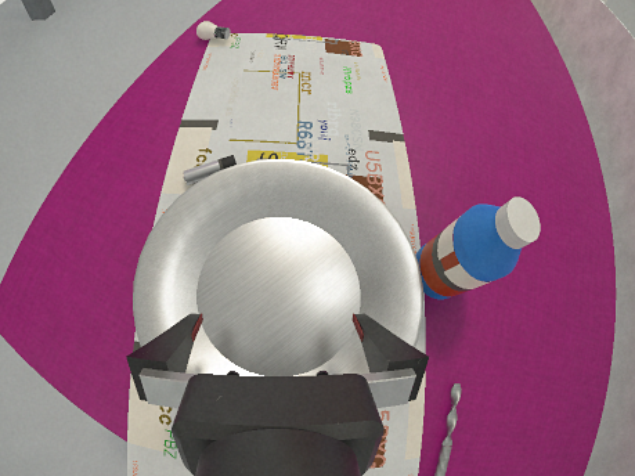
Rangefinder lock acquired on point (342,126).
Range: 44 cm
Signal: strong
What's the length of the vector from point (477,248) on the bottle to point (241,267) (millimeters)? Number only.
249
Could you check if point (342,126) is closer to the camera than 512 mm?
Yes
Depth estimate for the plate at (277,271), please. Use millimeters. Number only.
348
